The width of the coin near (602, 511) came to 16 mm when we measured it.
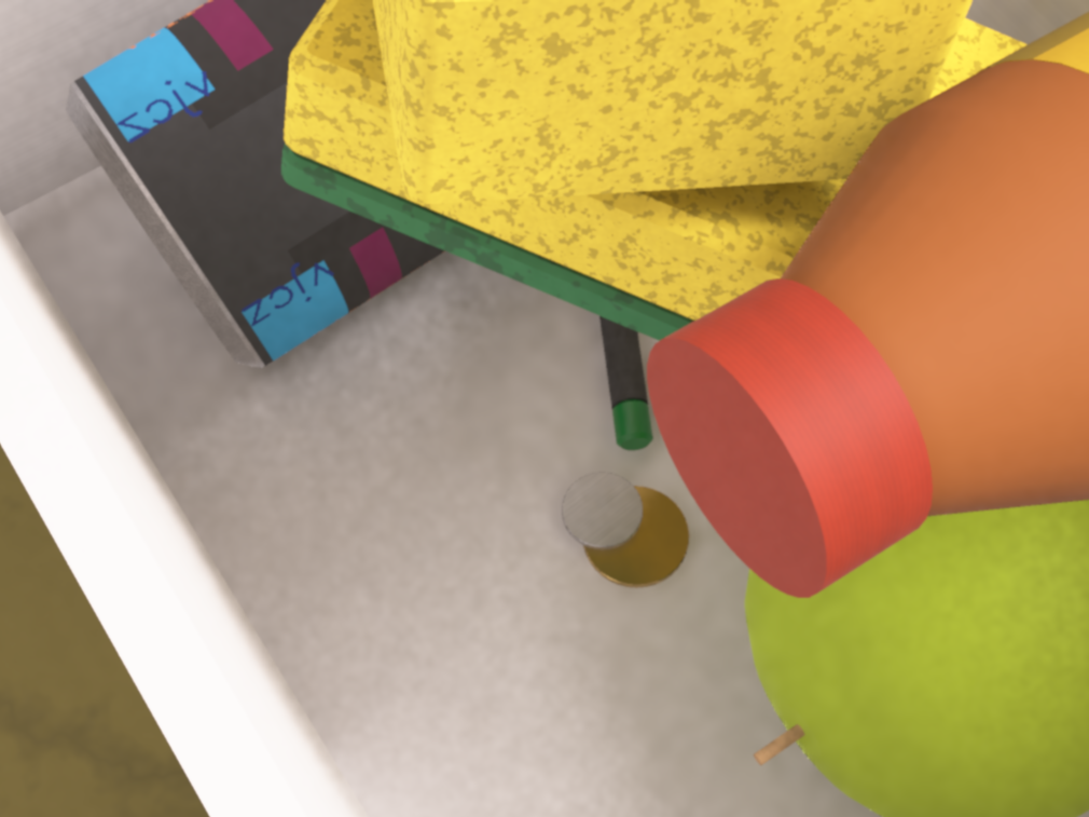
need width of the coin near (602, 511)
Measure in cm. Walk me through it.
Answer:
Actual size = 1.6 cm (your figure)
Answer: 1.6 cm
